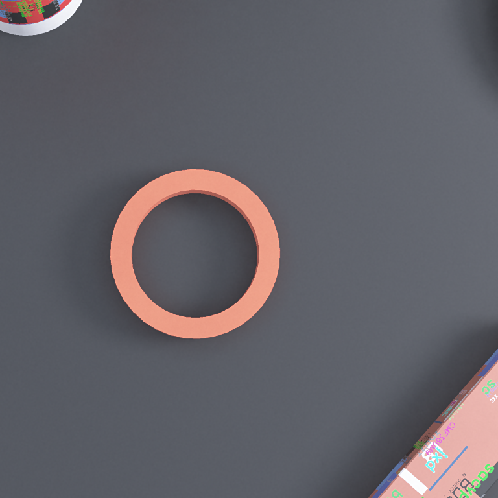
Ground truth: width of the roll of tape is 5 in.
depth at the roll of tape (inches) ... 59
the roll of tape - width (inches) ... 5
